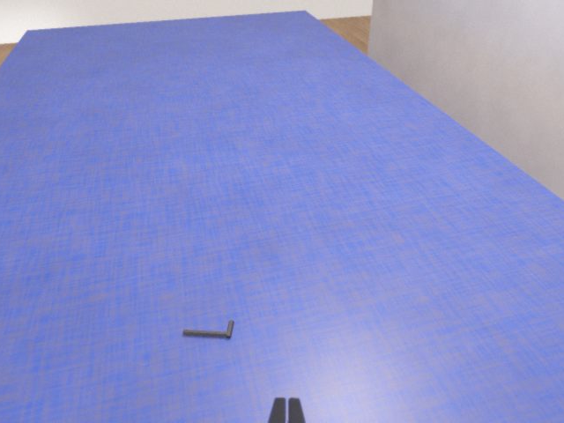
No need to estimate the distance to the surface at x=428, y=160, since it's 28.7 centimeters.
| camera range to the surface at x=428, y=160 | 28.7 centimeters. |
